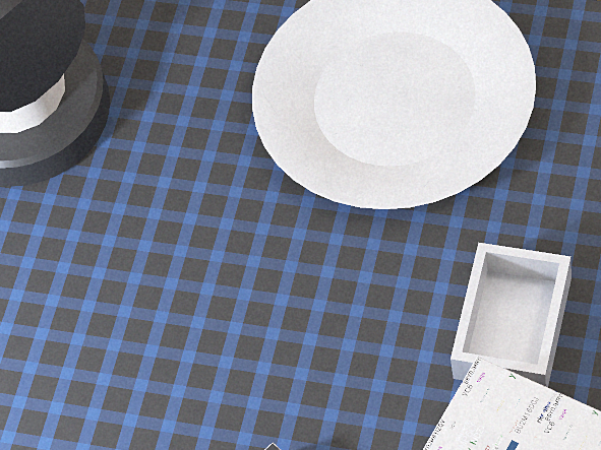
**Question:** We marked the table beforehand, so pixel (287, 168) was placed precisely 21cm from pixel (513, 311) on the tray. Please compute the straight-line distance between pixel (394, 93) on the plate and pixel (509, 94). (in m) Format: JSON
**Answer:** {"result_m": 0.09}

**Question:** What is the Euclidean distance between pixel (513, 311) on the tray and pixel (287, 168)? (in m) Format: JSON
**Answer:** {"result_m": 0.21}

